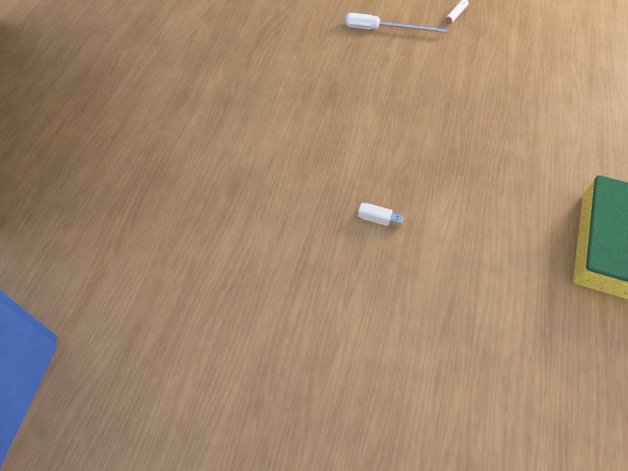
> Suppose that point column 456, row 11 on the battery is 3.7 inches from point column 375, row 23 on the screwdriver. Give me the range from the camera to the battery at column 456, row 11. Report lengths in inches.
22.5 inches from the camera.
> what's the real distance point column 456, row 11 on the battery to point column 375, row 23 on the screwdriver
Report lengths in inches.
According to the information above, 3.7 inches.
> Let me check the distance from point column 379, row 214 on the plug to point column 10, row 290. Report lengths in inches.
Straight line: 11.9 inches.
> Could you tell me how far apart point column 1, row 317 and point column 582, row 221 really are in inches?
I get 17.1 inches.
